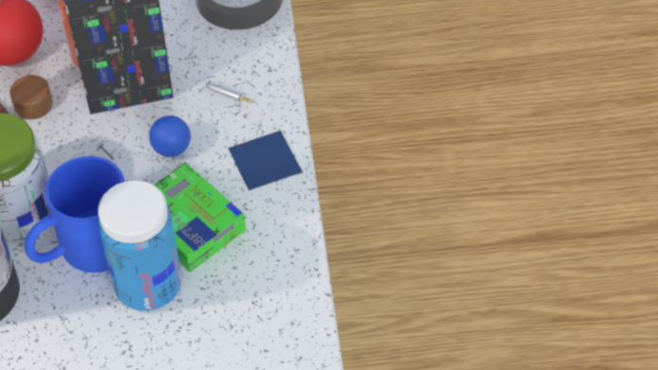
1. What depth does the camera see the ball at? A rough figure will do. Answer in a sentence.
The ball sits about 1.4 m away.
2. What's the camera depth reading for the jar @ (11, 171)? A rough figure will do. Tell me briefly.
Looks like 1.3 m.
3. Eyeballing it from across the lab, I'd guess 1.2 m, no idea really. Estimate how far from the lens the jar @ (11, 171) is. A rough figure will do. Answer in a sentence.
The camera is 1.3 m from the jar @ (11, 171).
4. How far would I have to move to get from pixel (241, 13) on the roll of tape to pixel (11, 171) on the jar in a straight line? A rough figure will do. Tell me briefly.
Somewhere around 0.4 m.
